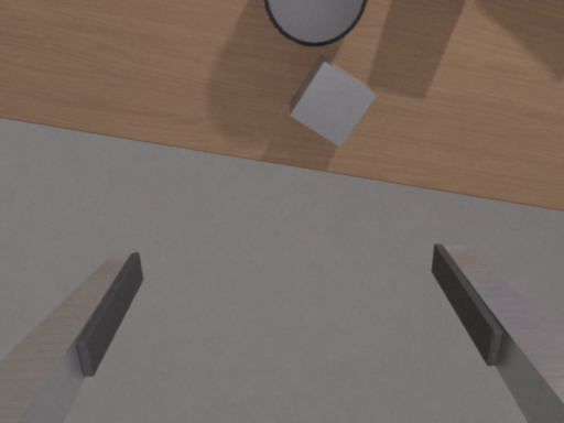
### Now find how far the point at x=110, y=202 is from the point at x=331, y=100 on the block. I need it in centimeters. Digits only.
114.6

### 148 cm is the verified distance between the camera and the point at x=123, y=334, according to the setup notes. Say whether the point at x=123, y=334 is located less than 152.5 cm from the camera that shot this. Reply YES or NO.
YES.

